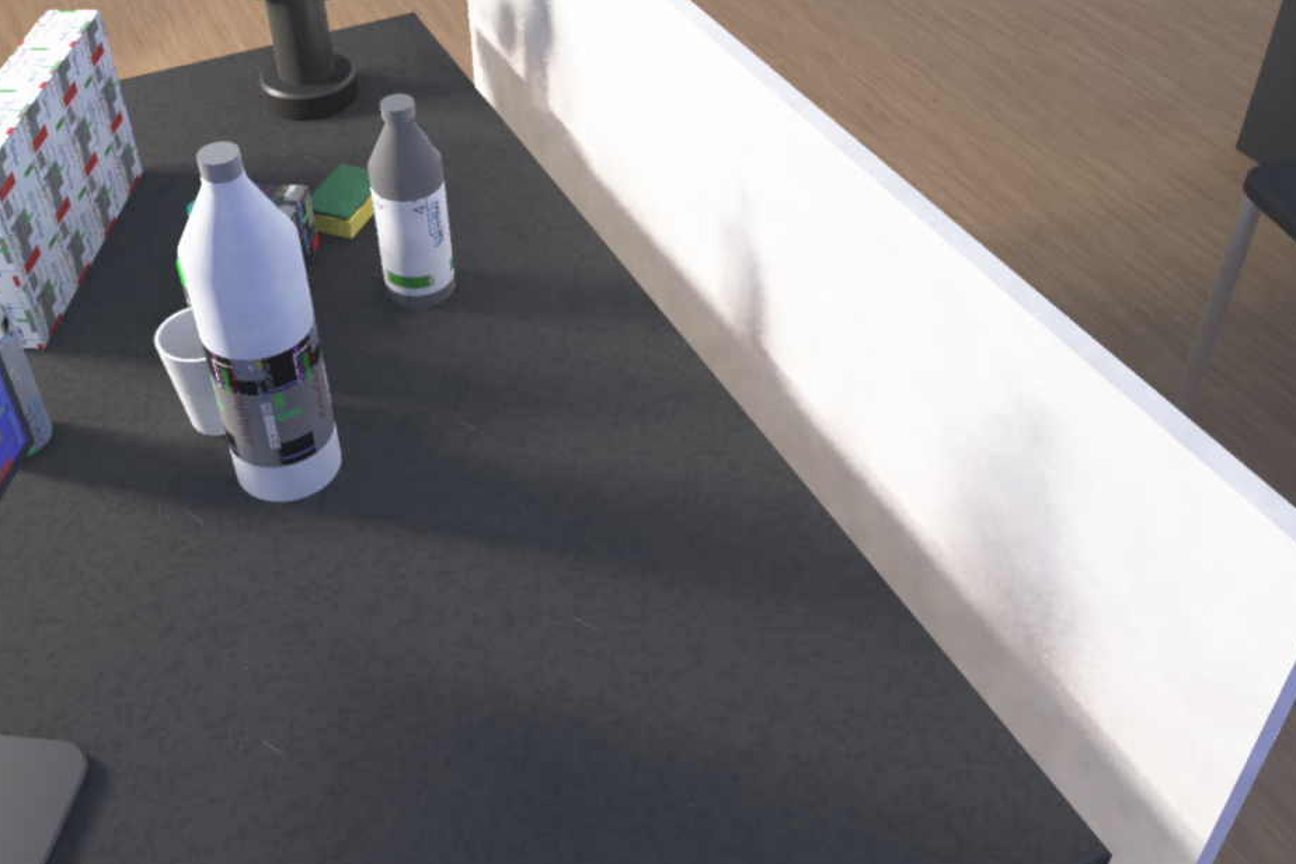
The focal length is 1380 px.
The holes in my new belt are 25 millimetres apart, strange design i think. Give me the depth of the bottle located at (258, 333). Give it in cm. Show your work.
Real size ≈ 8.5 cm
Edge pixels: (200, 334), (311, 307)
Apparent size = √((311 − 200)² + (334 − 307)²) = 114 px
Depth = focal length × real size ÷ apparent size = 1380 × 8.5 ÷ 114 = 102.9 cm
